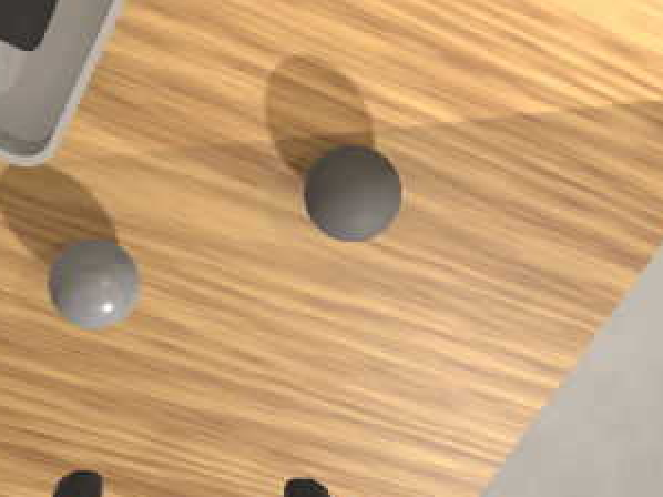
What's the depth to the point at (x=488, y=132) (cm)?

38.7

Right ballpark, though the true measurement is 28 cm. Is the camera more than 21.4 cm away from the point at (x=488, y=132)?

yes

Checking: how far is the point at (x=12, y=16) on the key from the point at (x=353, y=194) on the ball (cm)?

10.7

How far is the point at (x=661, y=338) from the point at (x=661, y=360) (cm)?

2.7

